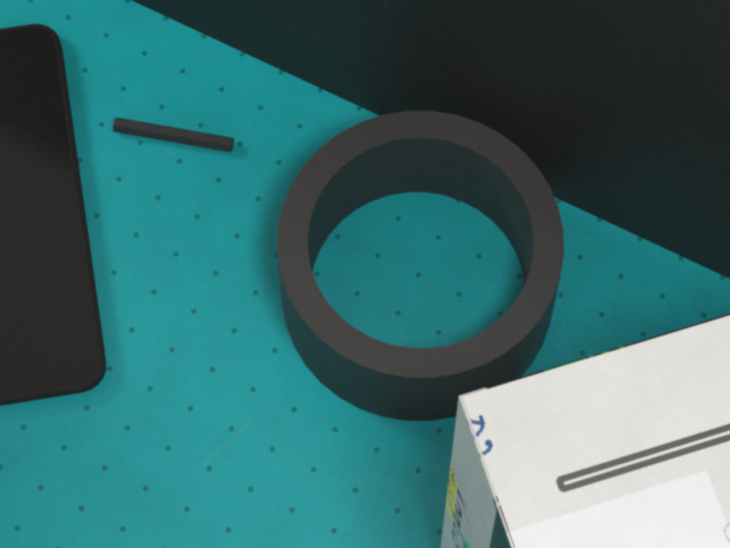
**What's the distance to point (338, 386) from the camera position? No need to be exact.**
0.83 meters

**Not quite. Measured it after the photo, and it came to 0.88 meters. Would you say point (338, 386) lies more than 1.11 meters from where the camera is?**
No

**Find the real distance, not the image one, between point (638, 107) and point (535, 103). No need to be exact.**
0.05 meters

